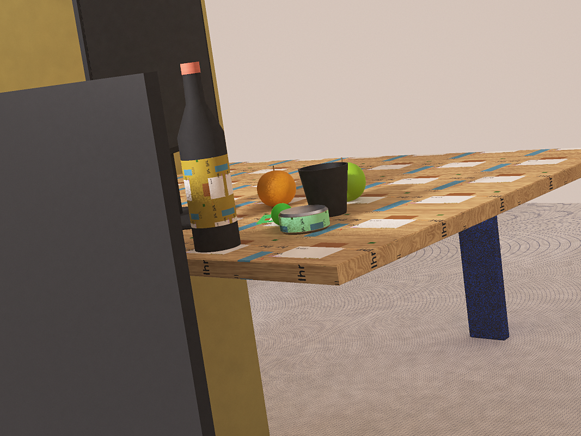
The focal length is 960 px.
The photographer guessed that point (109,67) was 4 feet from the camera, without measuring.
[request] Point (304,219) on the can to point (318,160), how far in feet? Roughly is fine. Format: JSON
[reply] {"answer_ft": 3}
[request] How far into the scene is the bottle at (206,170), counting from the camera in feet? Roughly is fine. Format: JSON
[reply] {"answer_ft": 5}
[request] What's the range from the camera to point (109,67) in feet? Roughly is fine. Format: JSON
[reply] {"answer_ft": 5}
